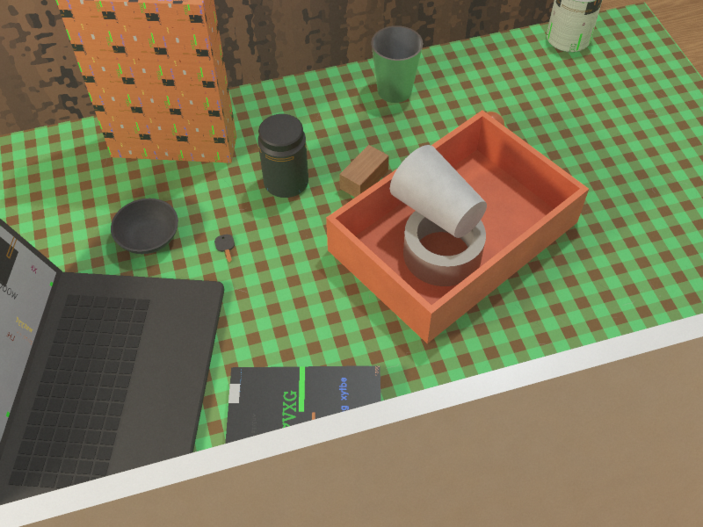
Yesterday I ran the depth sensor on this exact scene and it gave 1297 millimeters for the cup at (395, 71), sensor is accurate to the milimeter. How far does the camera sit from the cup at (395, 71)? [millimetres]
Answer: 1297 mm
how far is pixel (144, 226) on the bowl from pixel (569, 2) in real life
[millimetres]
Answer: 746 mm
